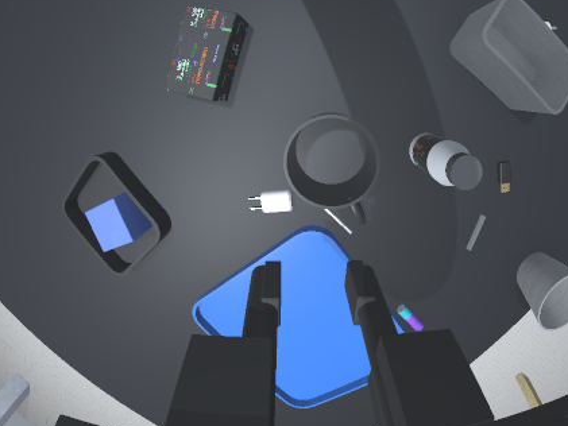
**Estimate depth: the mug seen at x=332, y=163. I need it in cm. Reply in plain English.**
About 36 centimeters from the camera.

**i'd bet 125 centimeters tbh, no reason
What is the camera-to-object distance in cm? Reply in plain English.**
36 centimeters, roughly.

